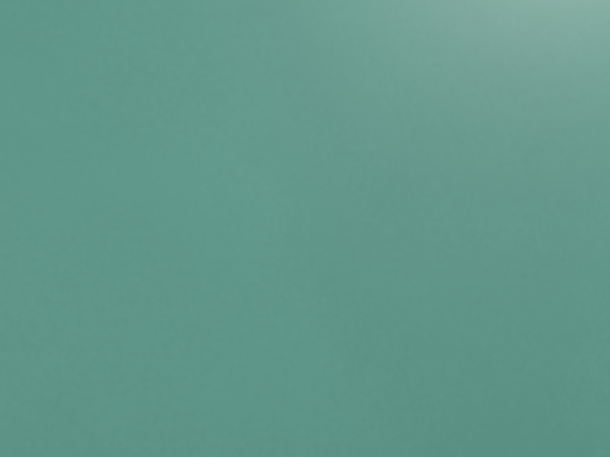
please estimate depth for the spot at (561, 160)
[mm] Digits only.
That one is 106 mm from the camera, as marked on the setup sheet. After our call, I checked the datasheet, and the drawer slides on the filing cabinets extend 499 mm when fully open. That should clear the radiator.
106
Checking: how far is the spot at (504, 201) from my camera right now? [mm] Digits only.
105
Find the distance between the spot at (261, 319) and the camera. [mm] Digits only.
102
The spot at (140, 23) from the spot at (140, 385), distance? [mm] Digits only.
39
